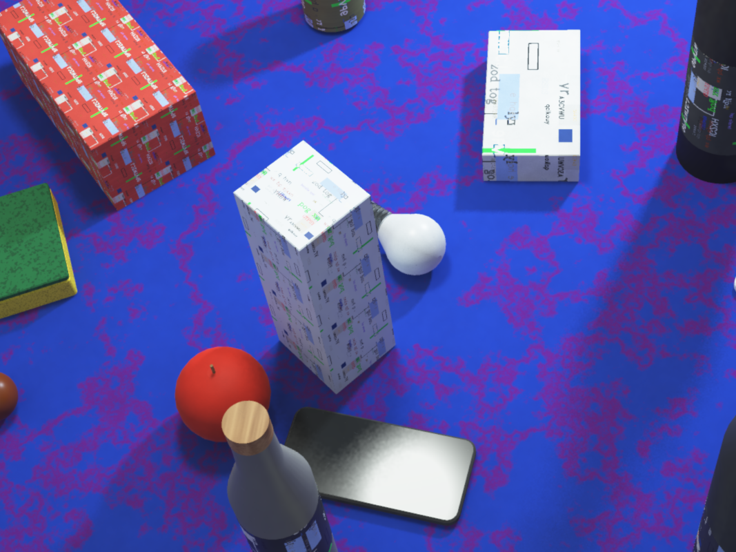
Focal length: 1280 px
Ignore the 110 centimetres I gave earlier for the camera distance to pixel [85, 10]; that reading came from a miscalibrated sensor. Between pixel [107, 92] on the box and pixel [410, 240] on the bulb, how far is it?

Estimated: 31.5 centimetres.

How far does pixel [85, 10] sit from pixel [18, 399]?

About 38.7 centimetres.

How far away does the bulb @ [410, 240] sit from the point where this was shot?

Its depth is about 108.5 centimetres.

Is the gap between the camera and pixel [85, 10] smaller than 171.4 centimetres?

yes

